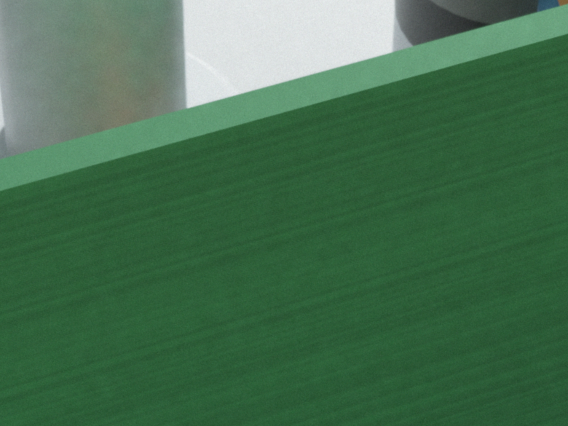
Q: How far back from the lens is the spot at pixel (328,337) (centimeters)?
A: 42
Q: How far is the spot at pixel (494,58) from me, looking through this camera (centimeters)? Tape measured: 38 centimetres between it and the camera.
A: 38
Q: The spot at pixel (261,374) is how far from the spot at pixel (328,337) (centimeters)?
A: 1.3
